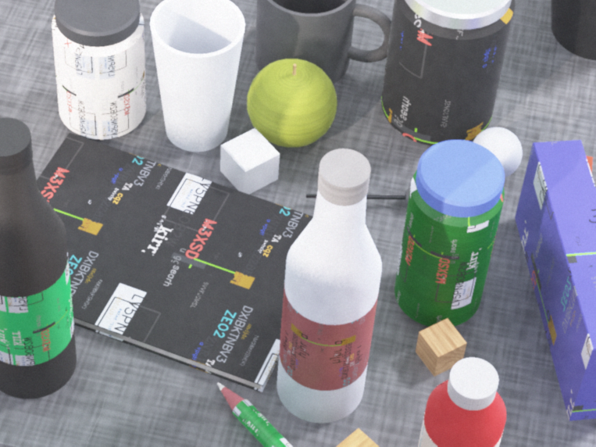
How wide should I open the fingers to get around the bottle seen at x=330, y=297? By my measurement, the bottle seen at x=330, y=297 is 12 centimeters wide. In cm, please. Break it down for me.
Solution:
Physical span = 12.0 cm (from the question)
There's nothing to calculate: the width is 12.0 cm.
